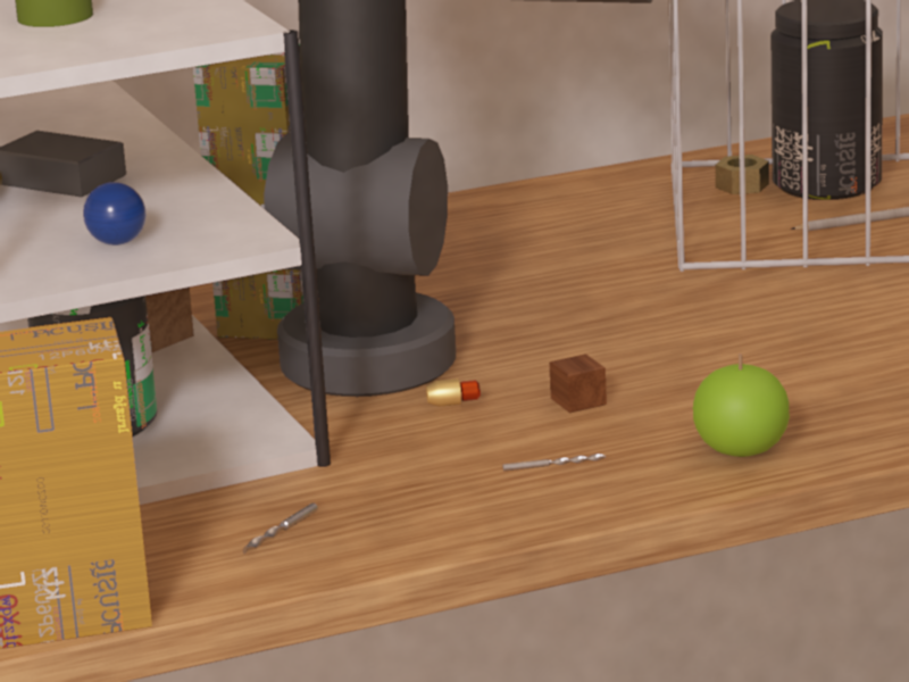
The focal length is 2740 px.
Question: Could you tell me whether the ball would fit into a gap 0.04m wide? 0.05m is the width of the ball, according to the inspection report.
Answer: No

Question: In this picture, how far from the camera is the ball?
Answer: 2.2m

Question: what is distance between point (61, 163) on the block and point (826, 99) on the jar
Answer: 0.84m

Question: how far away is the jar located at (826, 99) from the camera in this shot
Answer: 2.77m

